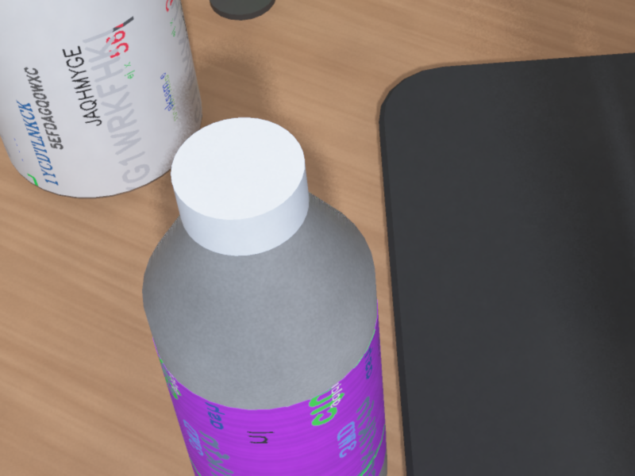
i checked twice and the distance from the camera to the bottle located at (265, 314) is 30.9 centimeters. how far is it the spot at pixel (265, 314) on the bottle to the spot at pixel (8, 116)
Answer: 18.1 centimeters.
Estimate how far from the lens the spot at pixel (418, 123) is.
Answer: 47.9 centimeters.
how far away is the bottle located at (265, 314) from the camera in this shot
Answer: 30.9 centimeters.
